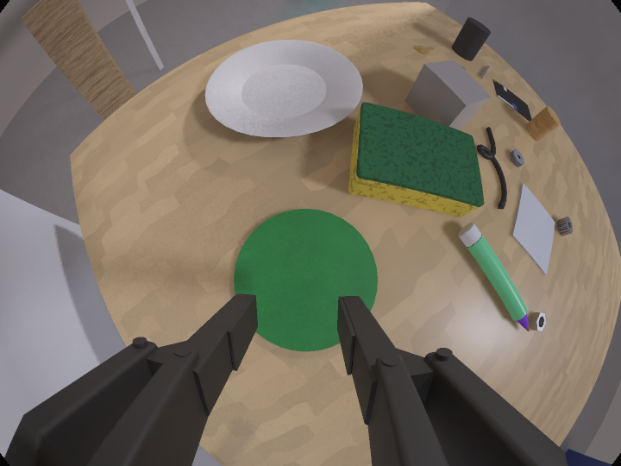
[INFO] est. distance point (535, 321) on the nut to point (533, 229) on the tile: 0.103 metres
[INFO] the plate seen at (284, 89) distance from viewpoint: 0.202 metres
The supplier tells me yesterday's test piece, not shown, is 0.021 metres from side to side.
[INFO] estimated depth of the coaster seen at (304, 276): 0.162 metres
